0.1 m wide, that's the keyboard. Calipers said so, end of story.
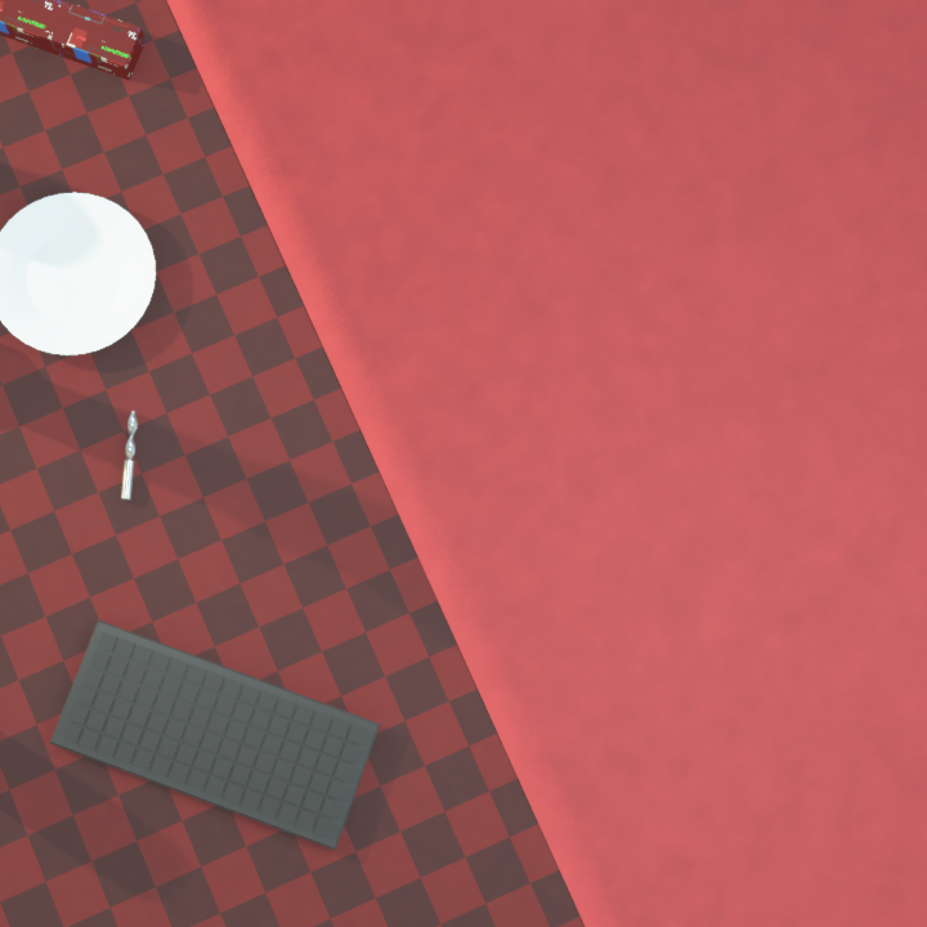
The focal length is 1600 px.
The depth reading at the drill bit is 1.27 m.
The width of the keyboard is 0.1 m.
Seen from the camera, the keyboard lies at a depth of 1.23 m.
